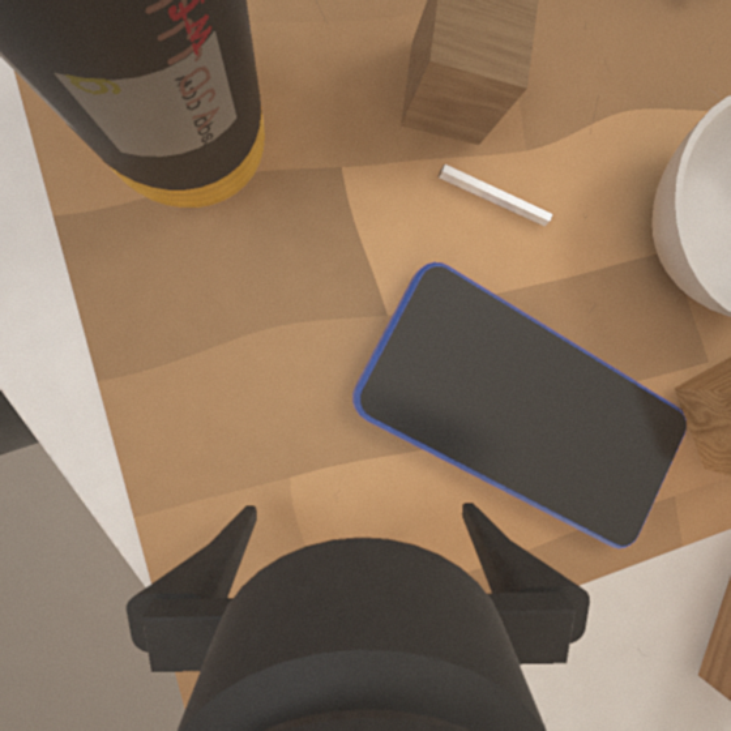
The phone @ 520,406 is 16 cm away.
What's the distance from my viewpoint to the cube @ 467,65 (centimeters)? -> 12.5 cm.
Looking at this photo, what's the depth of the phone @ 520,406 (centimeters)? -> 16 cm.
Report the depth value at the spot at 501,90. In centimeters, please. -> 13.2 cm.
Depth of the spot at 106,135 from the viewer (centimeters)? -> 9.7 cm.
